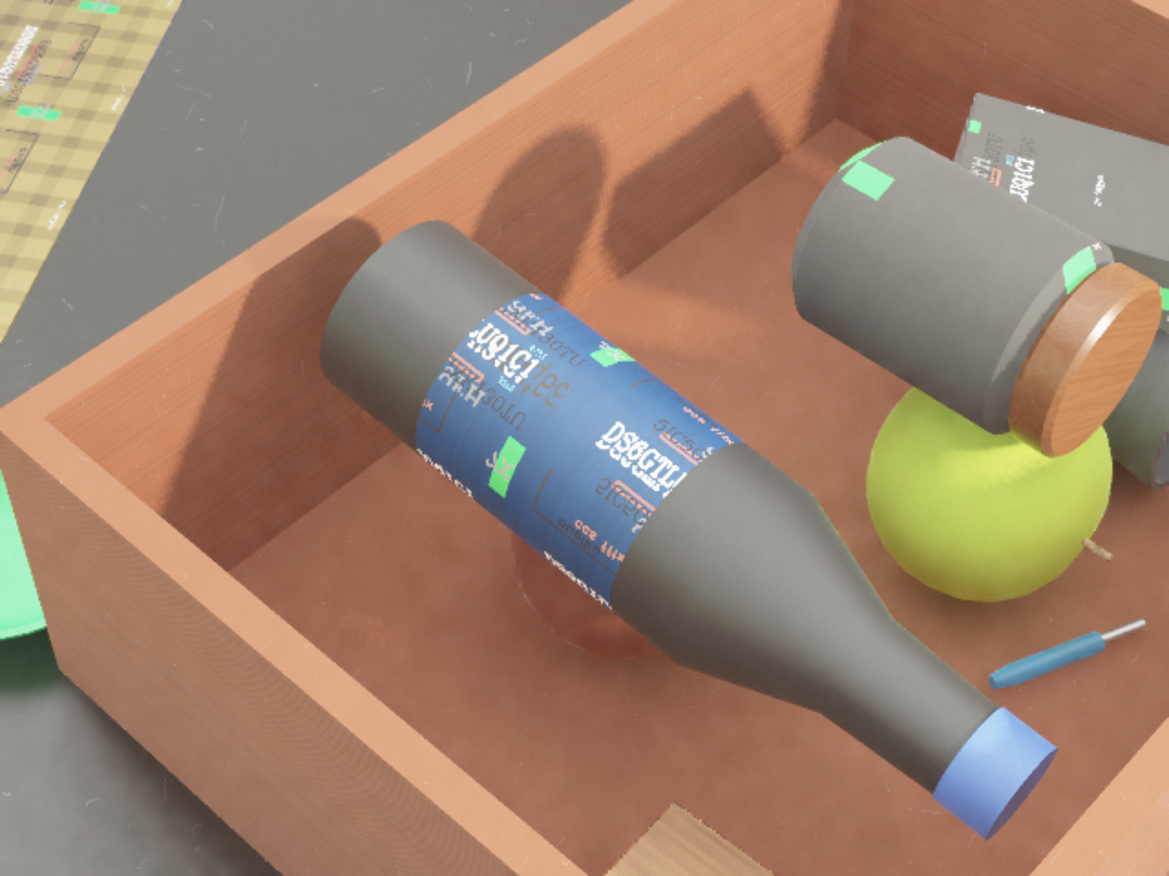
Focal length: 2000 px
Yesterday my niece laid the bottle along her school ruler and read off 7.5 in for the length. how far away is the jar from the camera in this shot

18.2 in

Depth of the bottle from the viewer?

17 in

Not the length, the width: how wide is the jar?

2 in

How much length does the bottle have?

7.5 in

